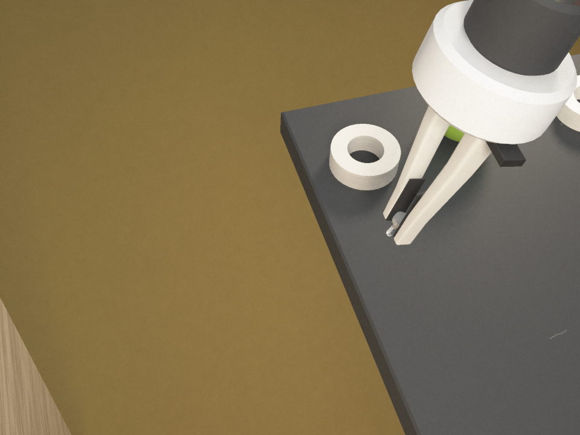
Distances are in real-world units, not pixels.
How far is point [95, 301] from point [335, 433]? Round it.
About 21 inches
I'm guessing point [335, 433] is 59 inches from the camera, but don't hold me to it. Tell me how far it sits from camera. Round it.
About 54 inches
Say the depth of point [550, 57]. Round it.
About 15 inches
